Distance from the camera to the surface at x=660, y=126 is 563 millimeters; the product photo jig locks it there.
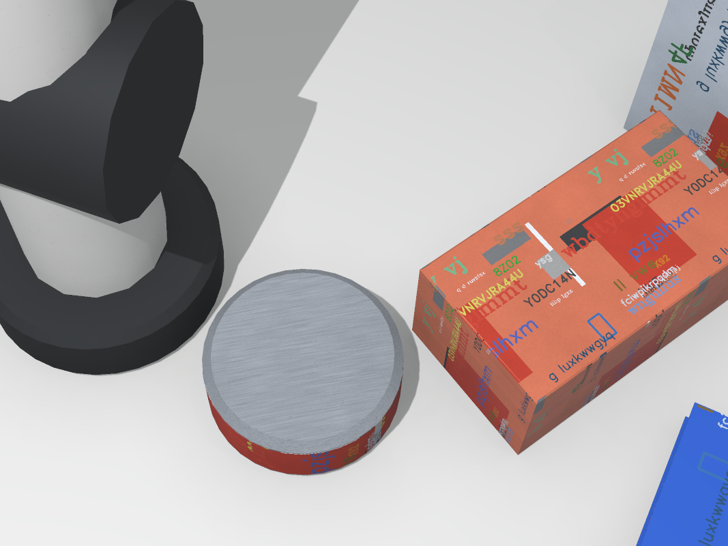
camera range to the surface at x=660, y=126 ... 563 millimeters
